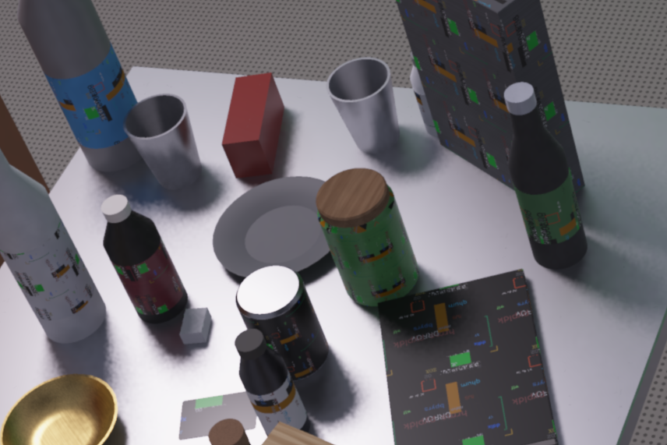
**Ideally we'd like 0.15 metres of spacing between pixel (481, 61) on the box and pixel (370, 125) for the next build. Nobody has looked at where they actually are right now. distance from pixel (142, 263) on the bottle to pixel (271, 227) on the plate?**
About 0.19 metres.

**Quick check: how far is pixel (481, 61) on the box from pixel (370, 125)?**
About 0.24 metres.

